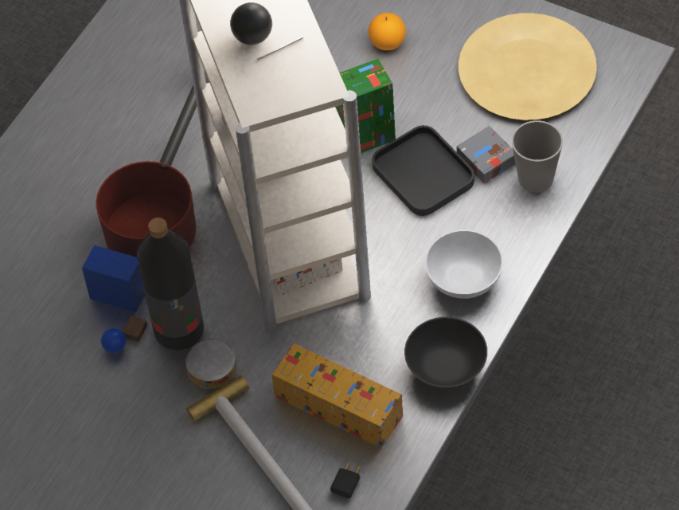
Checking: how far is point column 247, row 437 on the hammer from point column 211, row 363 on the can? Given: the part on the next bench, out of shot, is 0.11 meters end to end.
Roughly 0.15 meters.
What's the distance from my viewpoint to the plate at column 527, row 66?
It's 4.16 meters away.
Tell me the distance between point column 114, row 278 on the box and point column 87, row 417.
Somewhere around 0.24 meters.
